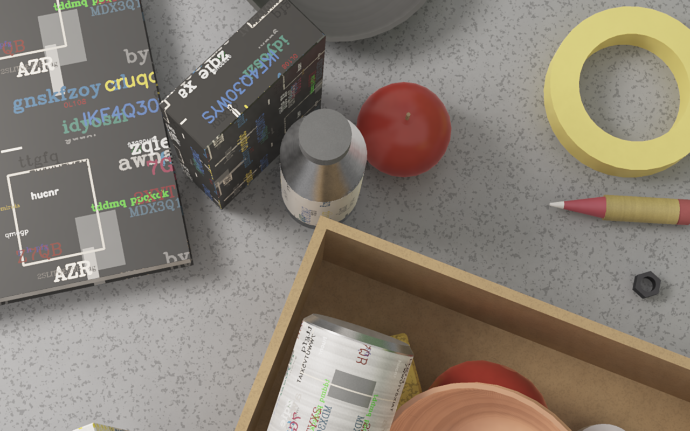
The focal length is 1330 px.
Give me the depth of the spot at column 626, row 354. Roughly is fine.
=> approx. 80 cm
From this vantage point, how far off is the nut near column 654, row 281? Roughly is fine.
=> approx. 90 cm
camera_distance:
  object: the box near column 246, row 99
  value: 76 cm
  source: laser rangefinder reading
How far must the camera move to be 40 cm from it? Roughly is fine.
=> 36 cm
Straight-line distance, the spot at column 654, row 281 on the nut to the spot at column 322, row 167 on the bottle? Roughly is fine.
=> approx. 27 cm
